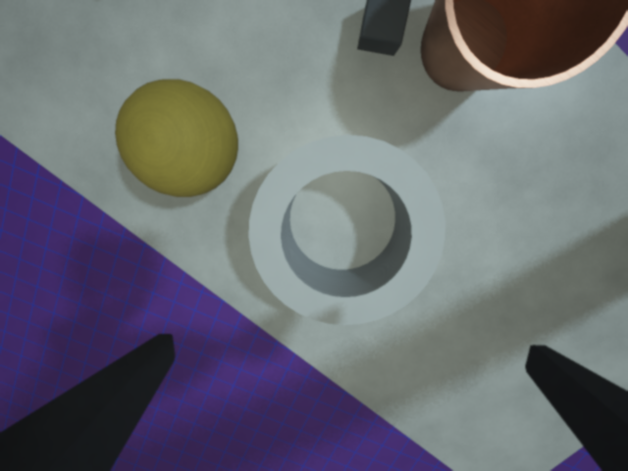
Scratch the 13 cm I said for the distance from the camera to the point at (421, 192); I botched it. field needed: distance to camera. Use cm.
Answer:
roughly 17.8 centimeters
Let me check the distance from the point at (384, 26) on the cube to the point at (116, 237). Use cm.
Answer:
roughly 23.3 centimeters
